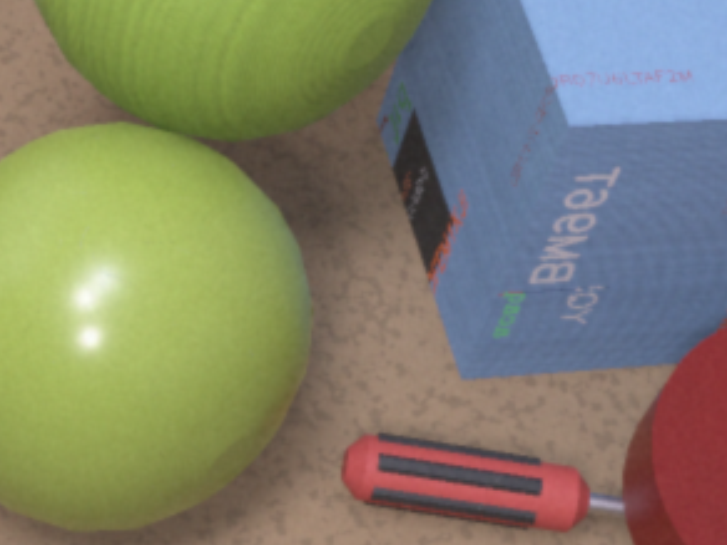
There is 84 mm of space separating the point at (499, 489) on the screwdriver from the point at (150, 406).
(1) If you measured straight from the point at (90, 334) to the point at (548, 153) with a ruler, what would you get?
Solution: Around 92 mm.
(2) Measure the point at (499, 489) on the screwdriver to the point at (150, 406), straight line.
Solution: 84 mm.
